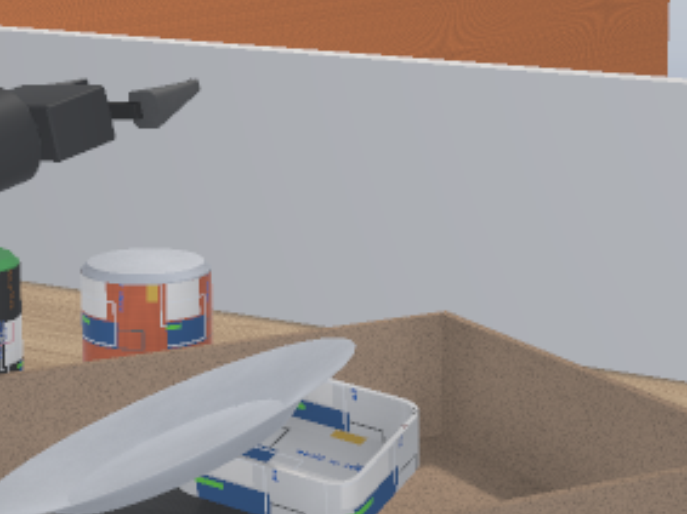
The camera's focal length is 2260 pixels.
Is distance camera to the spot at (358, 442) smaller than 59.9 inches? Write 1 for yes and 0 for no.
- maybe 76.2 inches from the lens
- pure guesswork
1
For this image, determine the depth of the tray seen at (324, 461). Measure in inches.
Along the camera's viewing axis, the tray seen at (324, 461) is 45 inches out.
